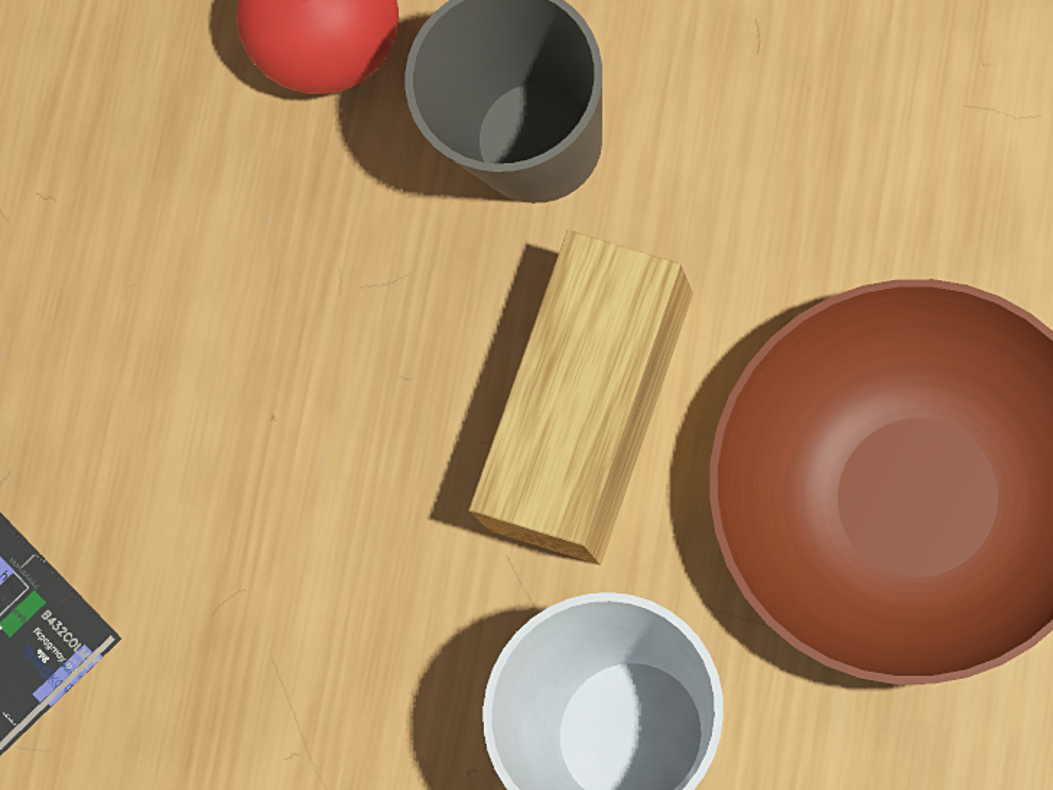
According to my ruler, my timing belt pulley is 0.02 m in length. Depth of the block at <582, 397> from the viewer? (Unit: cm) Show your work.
True span ≈ 11.5 cm
Endpoints: (533, 543), (632, 251)
Apparent span = sqrt((632 - 533)^2 + (543 - 251)^2) = 308 px
Focal length ≈ 3270 px
Depth = focal length * true span / apparent span = 3270 * 11.5 / 308 = 122.1 cm
